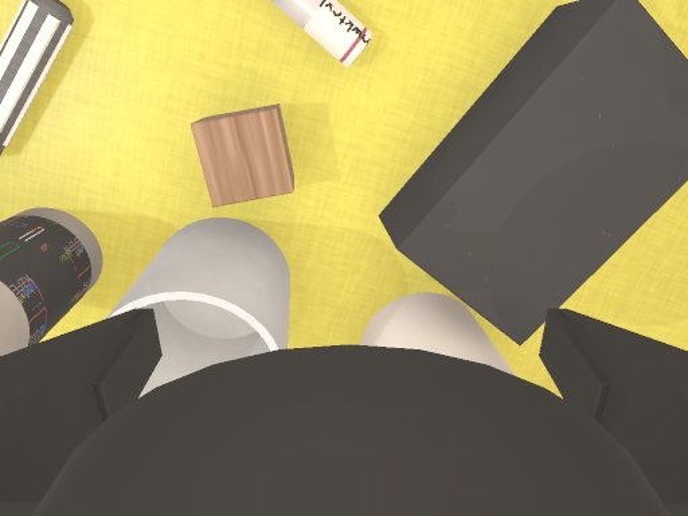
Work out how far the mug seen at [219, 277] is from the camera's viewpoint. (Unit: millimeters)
186 millimetres.
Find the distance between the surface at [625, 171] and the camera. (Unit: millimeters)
206 millimetres.
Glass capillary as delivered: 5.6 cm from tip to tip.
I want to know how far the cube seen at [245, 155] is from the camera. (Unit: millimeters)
210 millimetres.
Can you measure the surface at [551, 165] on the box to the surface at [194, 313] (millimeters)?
190 millimetres.
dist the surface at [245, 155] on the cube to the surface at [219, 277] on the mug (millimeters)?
57 millimetres.
